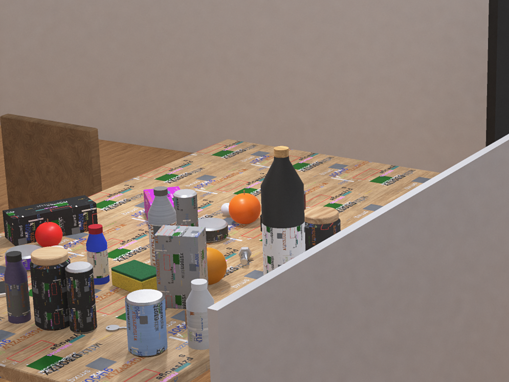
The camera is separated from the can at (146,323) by 2.48 m.
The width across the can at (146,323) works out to 0.07 m.
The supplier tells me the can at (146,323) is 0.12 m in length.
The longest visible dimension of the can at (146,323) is 0.12 m.
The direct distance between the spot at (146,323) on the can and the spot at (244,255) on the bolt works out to 0.49 m.
